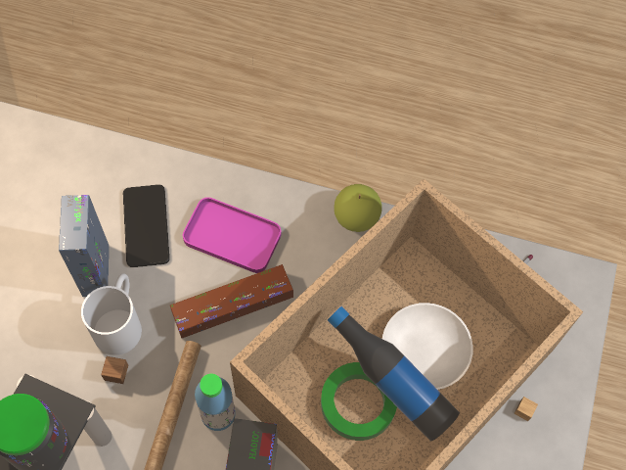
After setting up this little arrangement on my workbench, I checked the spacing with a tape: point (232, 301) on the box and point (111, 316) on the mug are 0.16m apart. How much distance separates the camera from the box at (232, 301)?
1.26m.
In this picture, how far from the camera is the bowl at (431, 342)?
1.26m.
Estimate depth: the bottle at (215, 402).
1.12m.
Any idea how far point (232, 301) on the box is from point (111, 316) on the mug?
0.16m.
